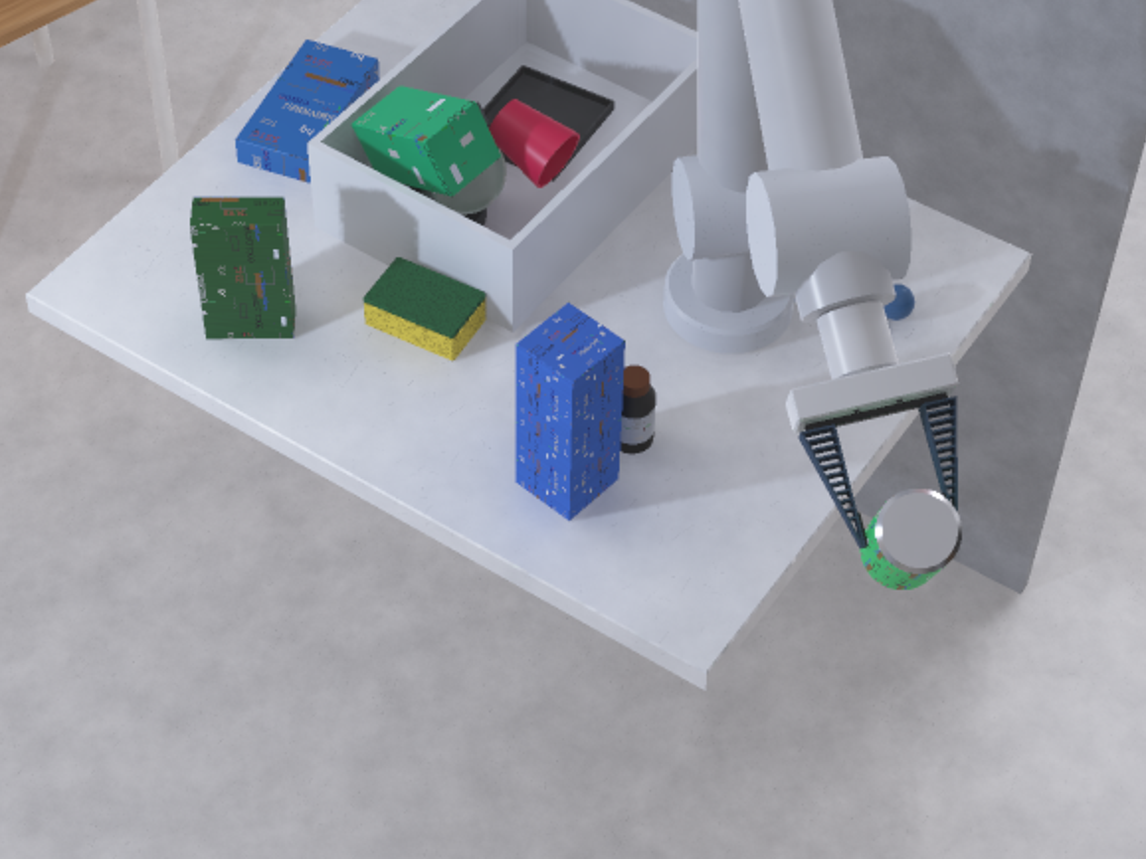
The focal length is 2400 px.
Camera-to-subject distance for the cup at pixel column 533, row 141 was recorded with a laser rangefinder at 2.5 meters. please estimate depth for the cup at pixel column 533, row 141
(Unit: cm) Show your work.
Distance ≈ 250.0 cm (your figure)
No estimate is needed, so the answer is 250.0 cm.
